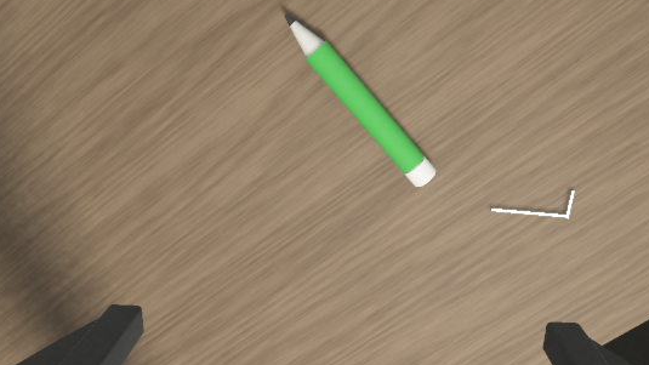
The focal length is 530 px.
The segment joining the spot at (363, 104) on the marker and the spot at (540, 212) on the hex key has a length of 132mm.
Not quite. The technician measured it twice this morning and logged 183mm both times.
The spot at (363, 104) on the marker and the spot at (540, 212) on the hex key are 183mm apart.
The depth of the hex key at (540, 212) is 456mm.
